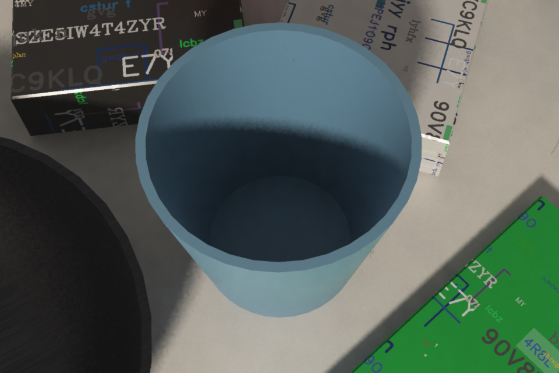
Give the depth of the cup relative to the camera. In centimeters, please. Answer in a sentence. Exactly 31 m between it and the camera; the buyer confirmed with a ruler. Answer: I think there's been a mix-up: it looks like 31cm, not 31 m.
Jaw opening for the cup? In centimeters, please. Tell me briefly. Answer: About 8cm.
